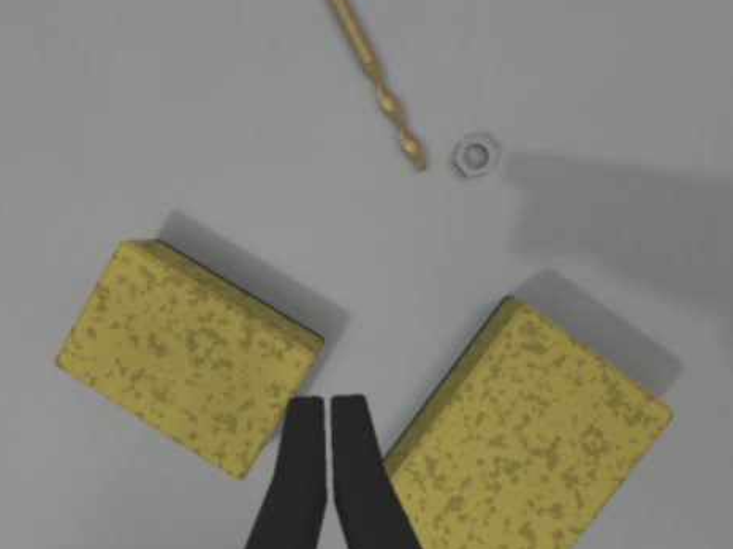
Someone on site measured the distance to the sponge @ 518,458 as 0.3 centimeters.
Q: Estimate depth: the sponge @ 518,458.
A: I think there's been a mix-up: it looks like 23.9 centimeters, not 0.3 centimeters.
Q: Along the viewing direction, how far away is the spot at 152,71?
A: 27.2 centimeters
